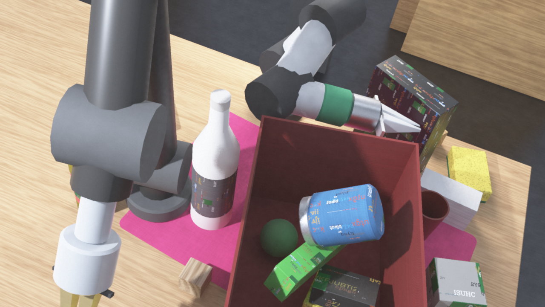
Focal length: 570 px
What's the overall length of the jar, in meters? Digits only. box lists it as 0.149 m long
0.149
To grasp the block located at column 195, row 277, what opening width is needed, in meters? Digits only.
0.058
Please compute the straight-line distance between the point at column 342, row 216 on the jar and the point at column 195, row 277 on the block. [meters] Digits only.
0.344
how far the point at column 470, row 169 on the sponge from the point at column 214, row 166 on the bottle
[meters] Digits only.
0.686
